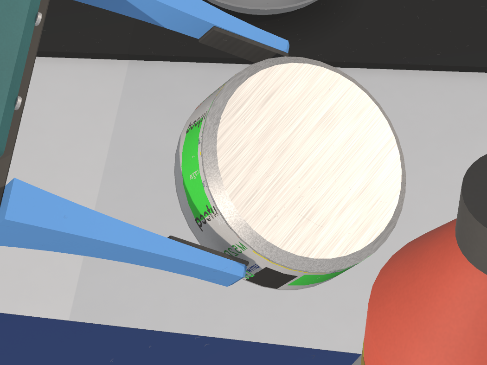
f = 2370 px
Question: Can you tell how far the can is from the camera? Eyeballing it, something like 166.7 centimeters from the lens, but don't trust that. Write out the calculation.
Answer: Actual span ~ 8.8 cm
Edges: (194, 235), (384, 112)
Span in pixels = sqrt((384 - 194)**2 + (235 - 112)**2) = 226 px
Distance = focal length * actual span / span in pixels = 2370 * 8.8 / 226 = 92.3 cm
